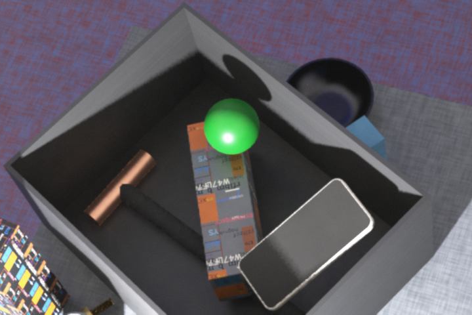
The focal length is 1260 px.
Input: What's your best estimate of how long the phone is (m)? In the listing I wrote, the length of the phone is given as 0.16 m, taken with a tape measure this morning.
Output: 0.16 m.
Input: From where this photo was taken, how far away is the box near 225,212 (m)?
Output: About 1.53 m.
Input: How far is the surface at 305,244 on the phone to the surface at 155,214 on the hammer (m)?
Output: About 0.25 m.
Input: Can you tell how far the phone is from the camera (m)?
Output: About 1.45 m.
